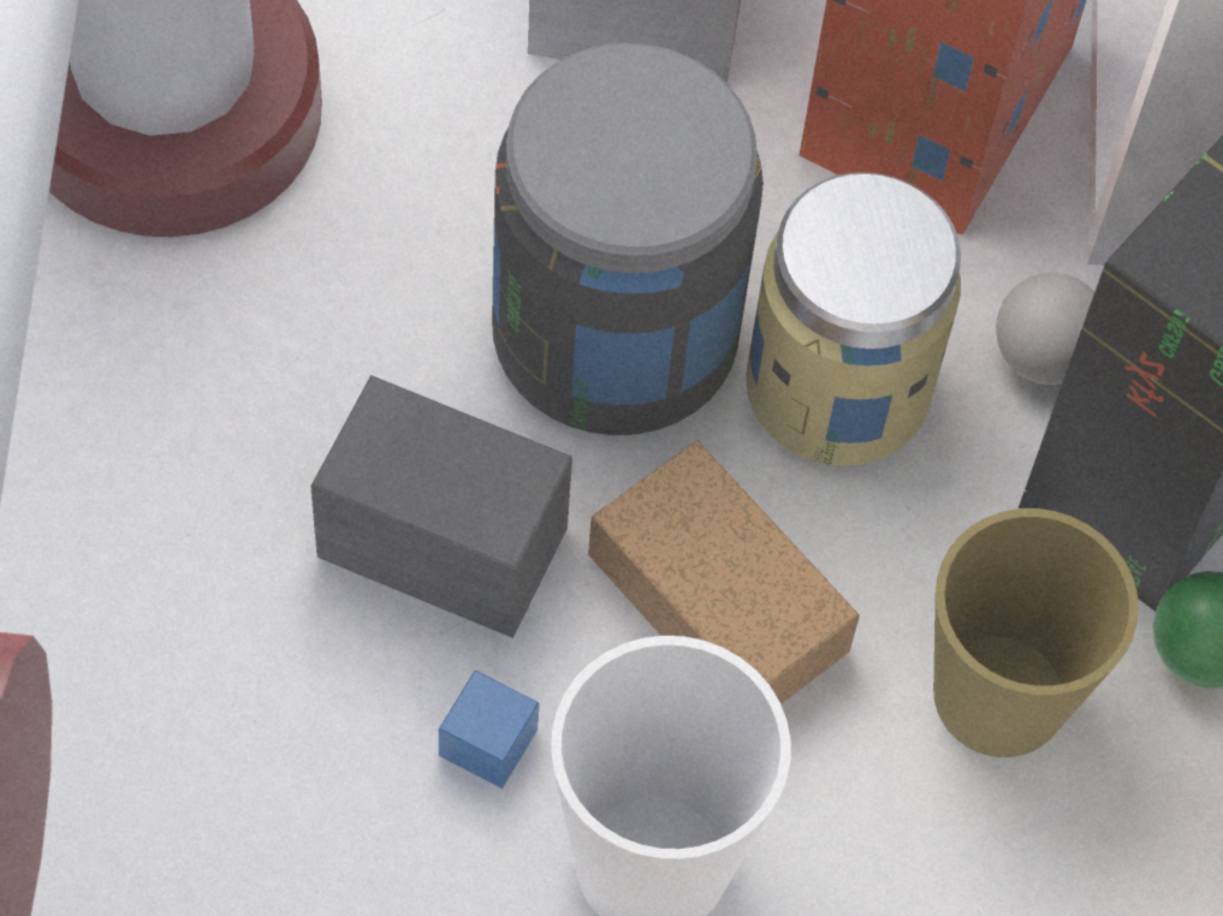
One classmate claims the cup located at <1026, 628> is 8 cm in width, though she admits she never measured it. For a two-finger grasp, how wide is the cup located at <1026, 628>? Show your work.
Depth ~ 101.2 cm
Endpoints: (934, 631), (1132, 635)
Size in pixels = sqrt((1132 - 934)**2 + (635 - 631)**2) = 198 px
Focal length ~ 3180 px
True size = depth * size in pixels / focal length = 101.2 * 198 / 3180 = 6.3 cm
